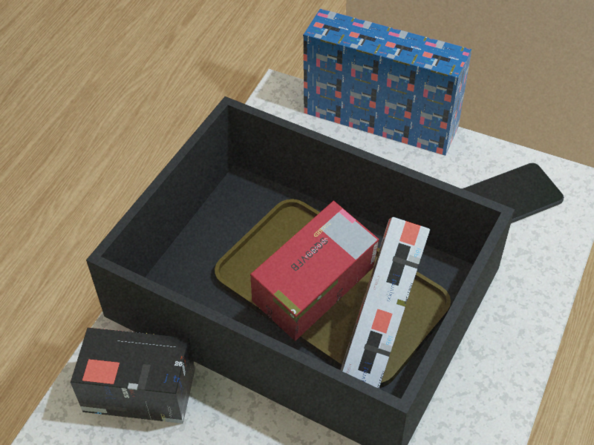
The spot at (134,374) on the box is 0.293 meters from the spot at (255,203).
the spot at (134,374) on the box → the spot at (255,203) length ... 0.293 meters.
